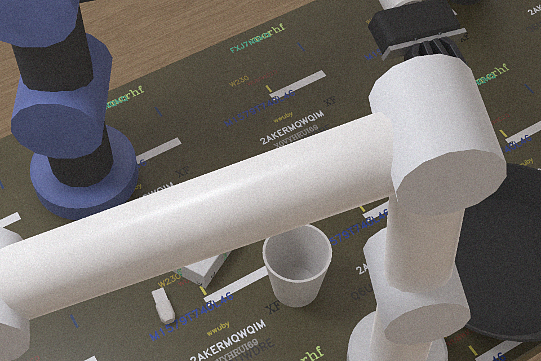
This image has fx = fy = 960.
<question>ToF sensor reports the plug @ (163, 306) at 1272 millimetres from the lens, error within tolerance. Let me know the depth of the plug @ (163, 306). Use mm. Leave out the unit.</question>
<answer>1272</answer>
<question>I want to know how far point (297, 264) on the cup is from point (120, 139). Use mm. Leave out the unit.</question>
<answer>322</answer>
